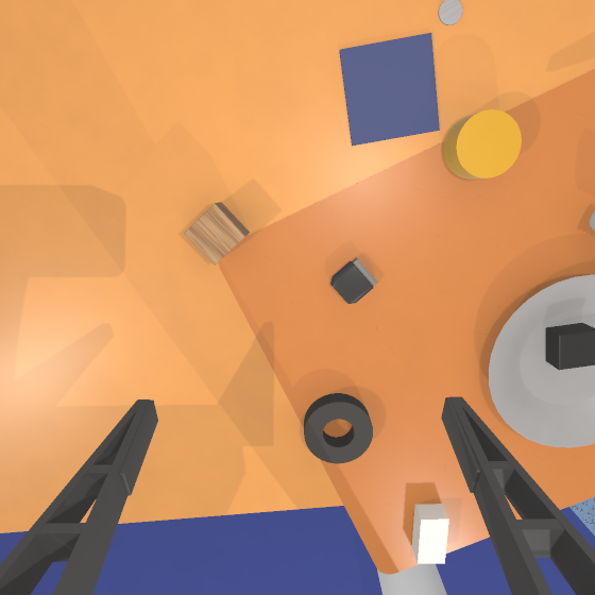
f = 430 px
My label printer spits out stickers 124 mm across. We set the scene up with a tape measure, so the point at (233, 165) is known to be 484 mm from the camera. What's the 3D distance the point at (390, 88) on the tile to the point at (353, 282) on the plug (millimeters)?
212
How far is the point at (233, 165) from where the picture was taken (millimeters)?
484
